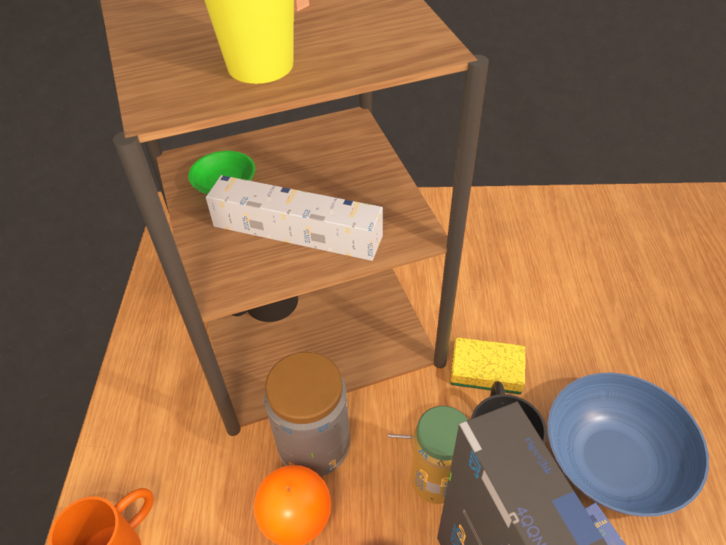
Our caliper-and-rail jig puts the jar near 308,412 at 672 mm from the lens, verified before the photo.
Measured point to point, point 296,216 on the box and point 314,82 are 189 mm apart.
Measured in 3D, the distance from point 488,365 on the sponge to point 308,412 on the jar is 284 mm.
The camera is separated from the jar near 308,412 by 672 mm.
